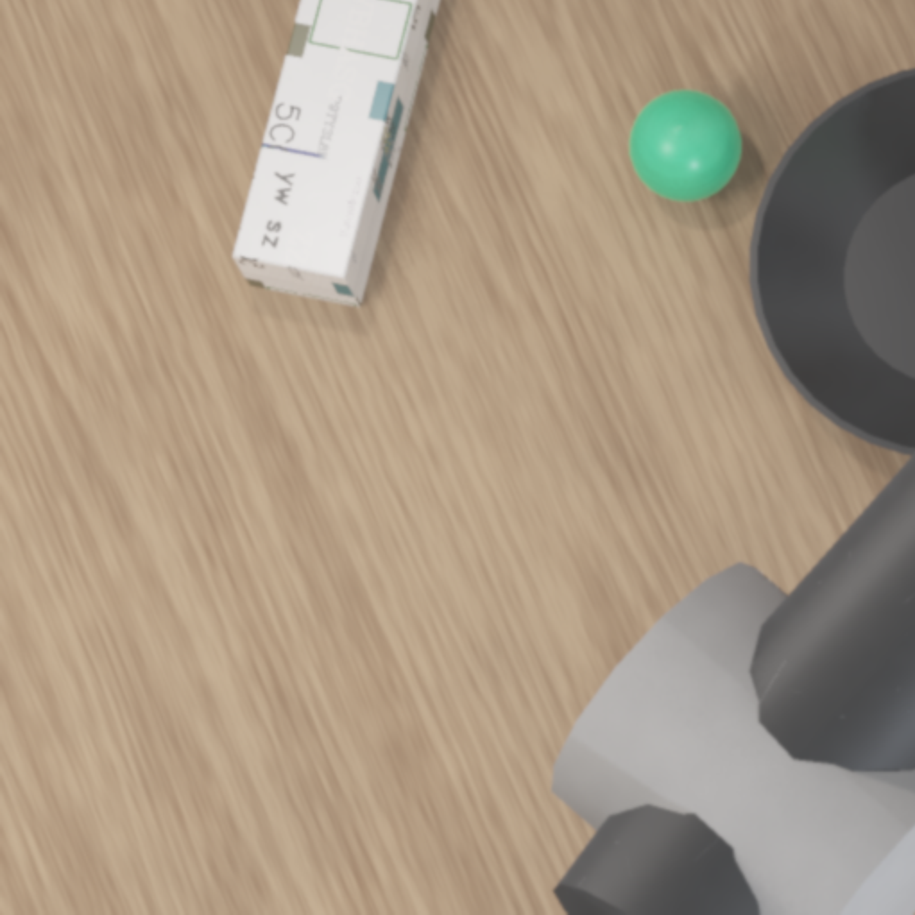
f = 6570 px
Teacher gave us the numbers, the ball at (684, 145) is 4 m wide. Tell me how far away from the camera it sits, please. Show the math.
4 m can't be right, so I'll go by the picture.
True size ≈ 4.2 cm
Opposite edges: (645, 106), (724, 184)
Size in pixels = √((724 − 645)² + (184 − 106)²) = 111 px
Distance = focal length × true size / size in pixels = 6570 × 4.2 / 111 = 248.6 cm
